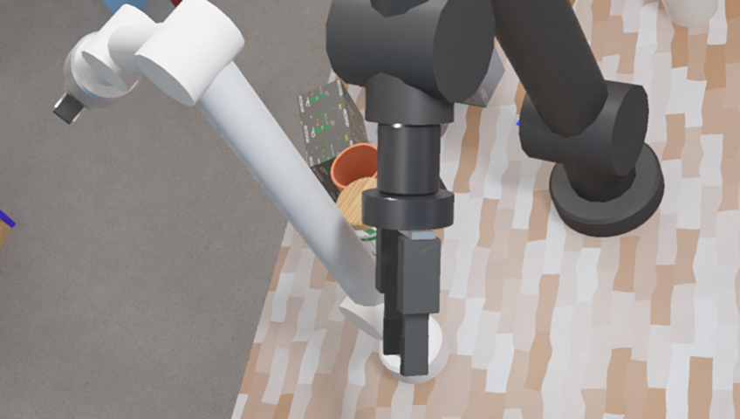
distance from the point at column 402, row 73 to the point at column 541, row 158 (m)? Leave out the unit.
0.34
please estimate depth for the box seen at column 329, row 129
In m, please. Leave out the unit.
1.325
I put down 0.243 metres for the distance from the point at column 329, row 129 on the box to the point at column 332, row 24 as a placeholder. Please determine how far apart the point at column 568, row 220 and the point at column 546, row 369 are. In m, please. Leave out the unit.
0.175
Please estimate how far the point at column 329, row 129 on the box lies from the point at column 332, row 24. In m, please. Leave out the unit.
0.476
